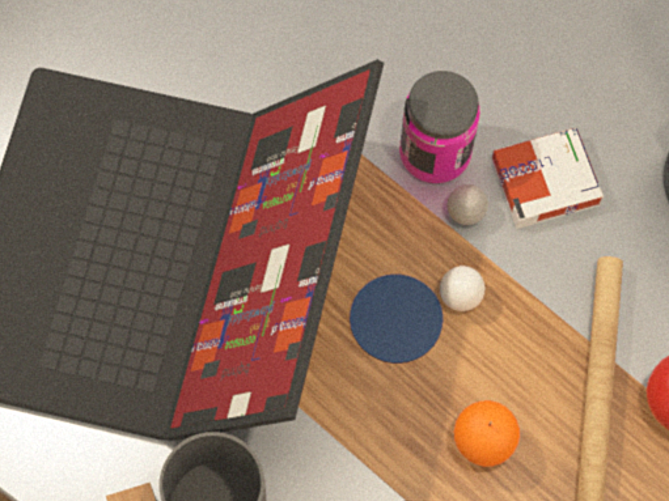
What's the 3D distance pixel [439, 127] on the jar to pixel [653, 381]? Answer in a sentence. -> The direct distance between pixel [439, 127] on the jar and pixel [653, 381] works out to 0.31 metres.
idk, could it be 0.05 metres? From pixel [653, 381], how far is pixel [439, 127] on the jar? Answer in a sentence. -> The straight-line distance between pixel [439, 127] on the jar and pixel [653, 381] is 0.31 metres.
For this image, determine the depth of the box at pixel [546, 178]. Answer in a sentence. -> Along the camera's viewing axis, the box at pixel [546, 178] is 1.72 metres out.
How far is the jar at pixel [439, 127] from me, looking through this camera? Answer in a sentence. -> The camera depth at the jar at pixel [439, 127] is 1.64 metres.
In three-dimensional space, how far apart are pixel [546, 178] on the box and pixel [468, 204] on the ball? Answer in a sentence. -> The Euclidean distance from pixel [546, 178] on the box to pixel [468, 204] on the ball measures 0.09 metres.
